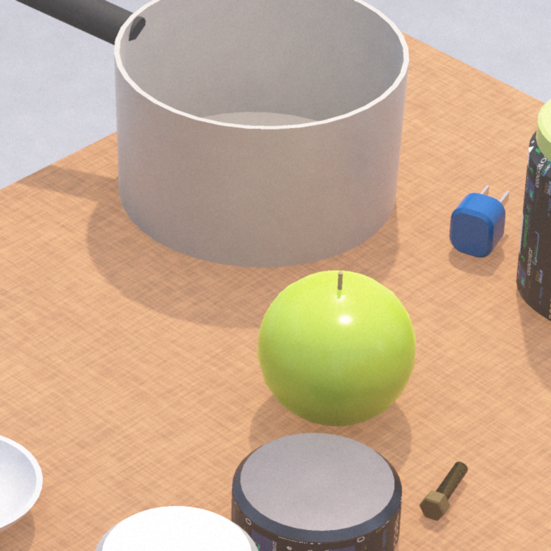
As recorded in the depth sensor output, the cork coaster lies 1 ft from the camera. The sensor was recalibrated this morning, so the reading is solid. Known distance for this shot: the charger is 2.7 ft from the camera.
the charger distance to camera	2.7 ft.
